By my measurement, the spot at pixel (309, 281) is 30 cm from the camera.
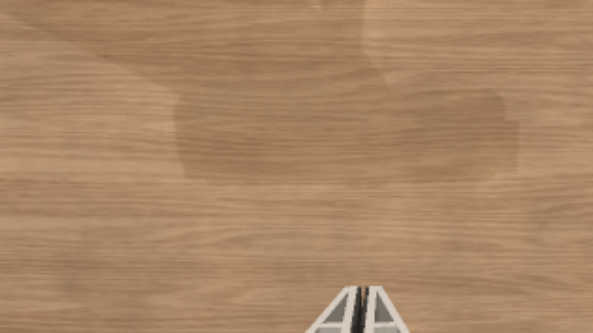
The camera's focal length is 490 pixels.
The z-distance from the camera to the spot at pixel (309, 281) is 30 cm.
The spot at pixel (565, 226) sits 26 cm from the camera.
